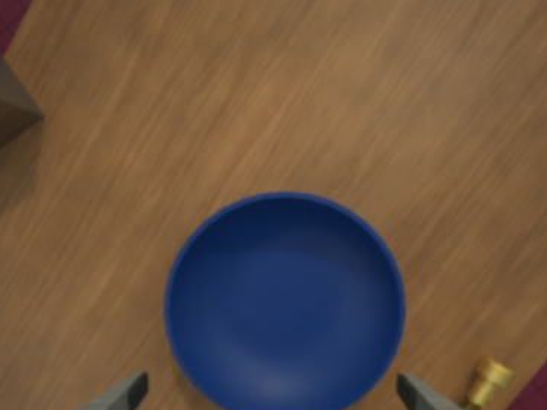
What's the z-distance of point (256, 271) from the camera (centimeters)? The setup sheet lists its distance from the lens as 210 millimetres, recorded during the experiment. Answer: 21 cm
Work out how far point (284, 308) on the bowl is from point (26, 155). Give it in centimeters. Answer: approx. 18.1 cm
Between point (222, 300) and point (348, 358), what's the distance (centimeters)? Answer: approx. 8.6 cm
